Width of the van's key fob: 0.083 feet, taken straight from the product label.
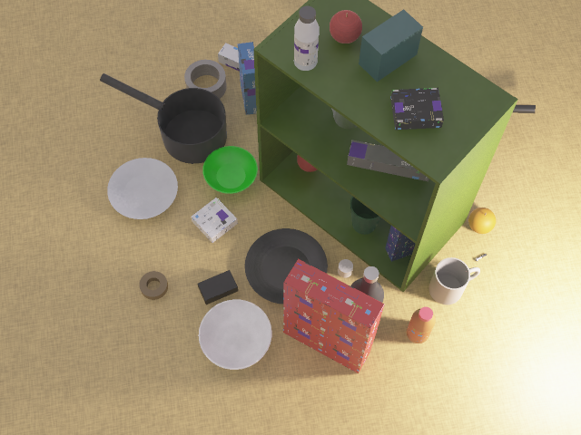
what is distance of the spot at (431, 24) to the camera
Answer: 7.8 feet
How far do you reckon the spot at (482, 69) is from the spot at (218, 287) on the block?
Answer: 3.1 feet
